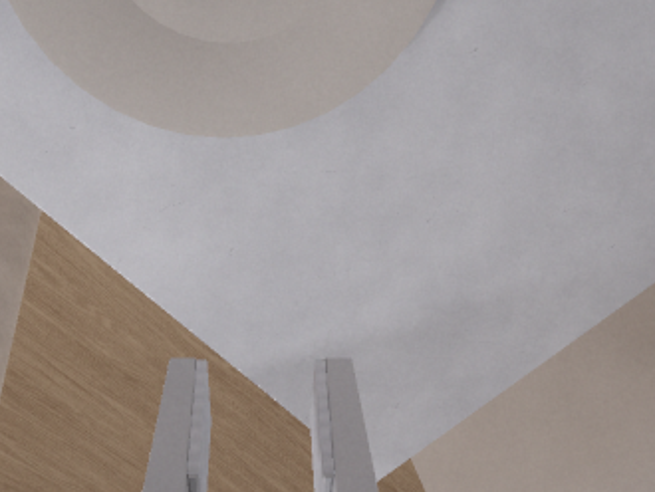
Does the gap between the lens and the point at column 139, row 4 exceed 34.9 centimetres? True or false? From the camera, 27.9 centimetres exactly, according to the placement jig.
False
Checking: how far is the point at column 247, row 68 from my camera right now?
Around 29.9 centimetres
